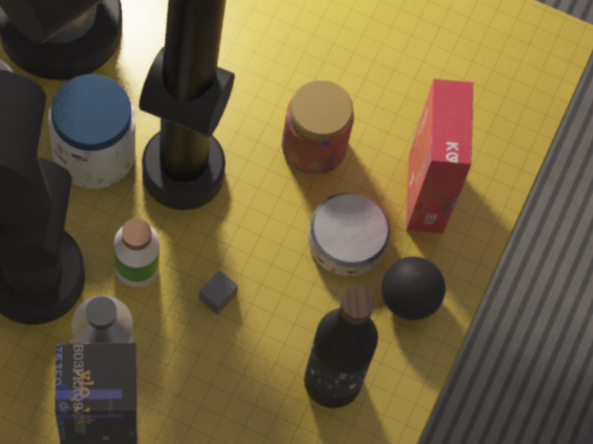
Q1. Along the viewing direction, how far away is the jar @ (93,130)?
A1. 5.8 ft

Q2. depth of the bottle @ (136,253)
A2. 5.7 ft

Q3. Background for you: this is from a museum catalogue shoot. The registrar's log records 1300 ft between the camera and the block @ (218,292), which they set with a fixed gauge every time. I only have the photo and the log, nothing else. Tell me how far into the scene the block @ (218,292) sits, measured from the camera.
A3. It looks closer to 5.9 ft, so I'd double-check that 1300 ft.

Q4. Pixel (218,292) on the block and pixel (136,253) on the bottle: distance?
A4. 0.3 ft

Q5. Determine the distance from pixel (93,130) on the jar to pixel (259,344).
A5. 0.9 ft

